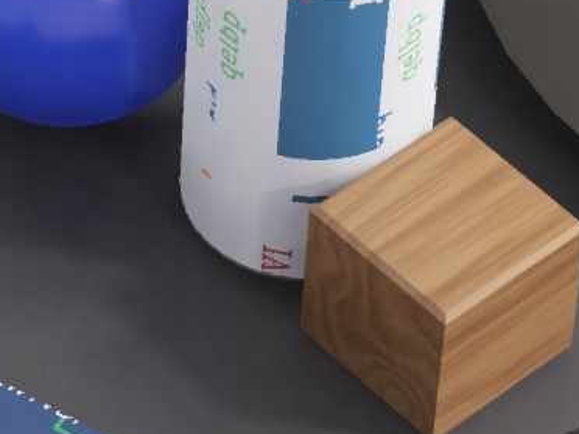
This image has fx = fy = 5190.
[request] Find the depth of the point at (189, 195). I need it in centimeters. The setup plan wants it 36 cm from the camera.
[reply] 111 cm
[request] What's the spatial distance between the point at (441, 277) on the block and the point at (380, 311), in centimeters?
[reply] 2 cm
